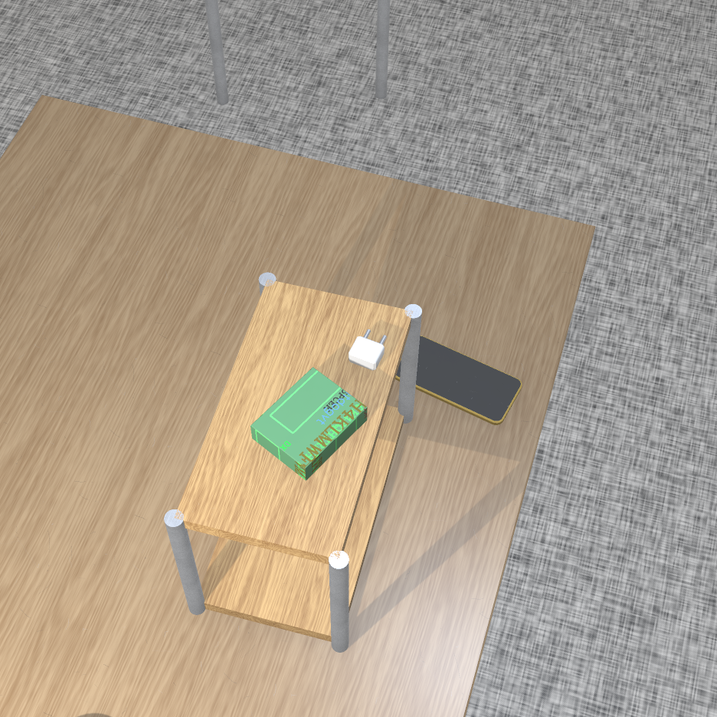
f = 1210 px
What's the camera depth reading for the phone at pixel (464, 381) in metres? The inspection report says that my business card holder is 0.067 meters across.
1.56 meters
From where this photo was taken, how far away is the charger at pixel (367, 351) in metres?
1.29 meters
